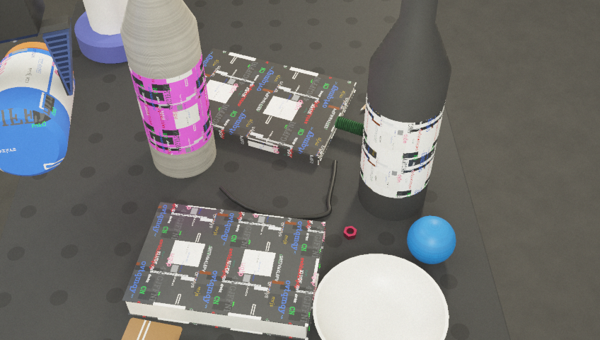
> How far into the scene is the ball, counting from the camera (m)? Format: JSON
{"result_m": 0.654}
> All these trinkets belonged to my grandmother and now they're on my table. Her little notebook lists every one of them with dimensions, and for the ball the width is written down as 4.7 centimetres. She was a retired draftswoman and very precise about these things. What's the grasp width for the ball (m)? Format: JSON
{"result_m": 0.047}
